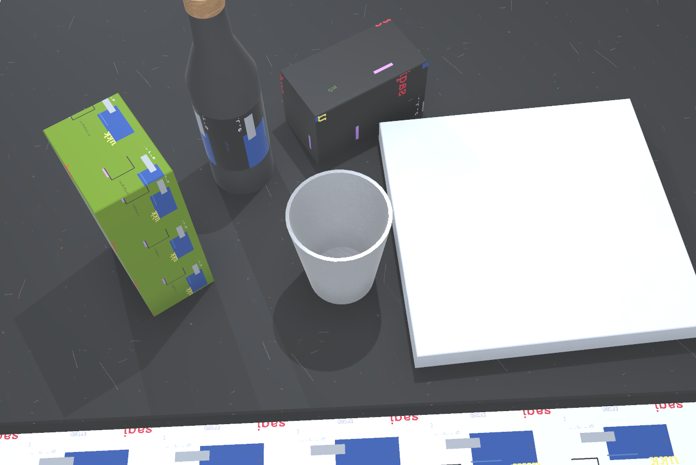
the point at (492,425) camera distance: 145.2 cm
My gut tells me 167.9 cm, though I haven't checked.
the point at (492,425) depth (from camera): 145.2 cm
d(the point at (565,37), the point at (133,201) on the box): 52.1 cm
